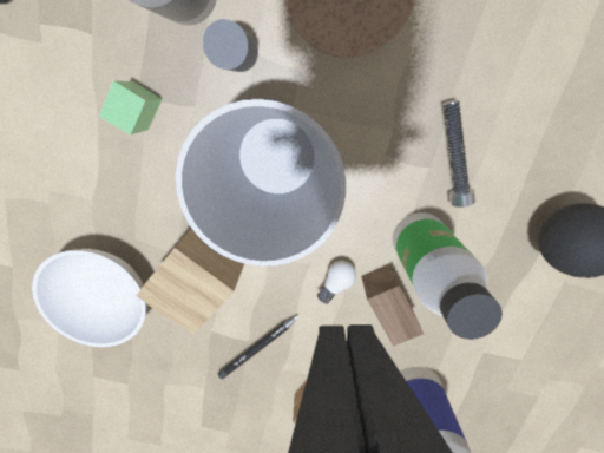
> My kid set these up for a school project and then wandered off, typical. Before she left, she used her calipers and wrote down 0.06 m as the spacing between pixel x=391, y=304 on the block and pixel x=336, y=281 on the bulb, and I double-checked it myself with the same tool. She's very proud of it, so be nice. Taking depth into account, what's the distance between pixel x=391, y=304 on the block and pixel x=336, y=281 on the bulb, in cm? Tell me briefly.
I get 6 centimetres.
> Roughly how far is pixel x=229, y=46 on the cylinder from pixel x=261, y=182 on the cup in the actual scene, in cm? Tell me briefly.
Straight line: 13.1 centimetres.
